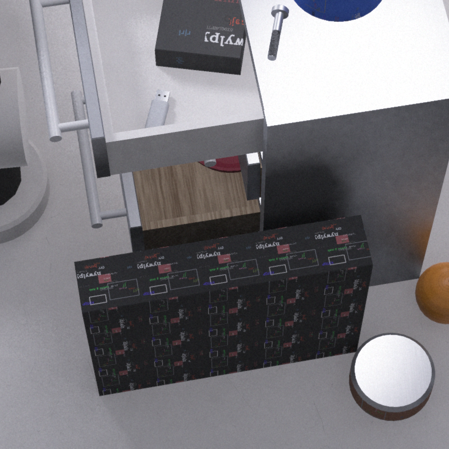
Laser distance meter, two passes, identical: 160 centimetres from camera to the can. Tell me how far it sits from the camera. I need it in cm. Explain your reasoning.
Distance ≈ 160.0 cm (from the question)
No estimate is needed, so the answer is 160.0 cm.
